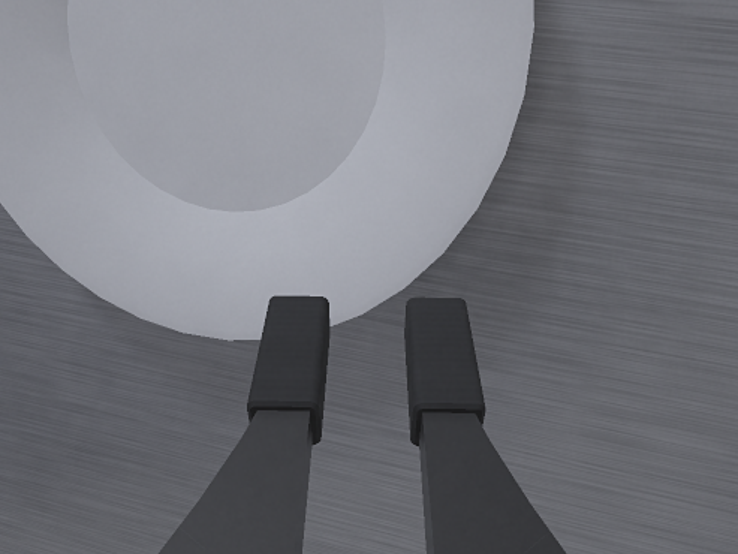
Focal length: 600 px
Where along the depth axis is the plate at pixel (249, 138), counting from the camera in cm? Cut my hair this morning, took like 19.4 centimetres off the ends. Approximately 16.8 centimetres
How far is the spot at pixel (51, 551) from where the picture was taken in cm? Approximately 24.8 centimetres
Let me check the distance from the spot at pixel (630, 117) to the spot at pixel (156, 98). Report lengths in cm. Approximately 12.8 centimetres
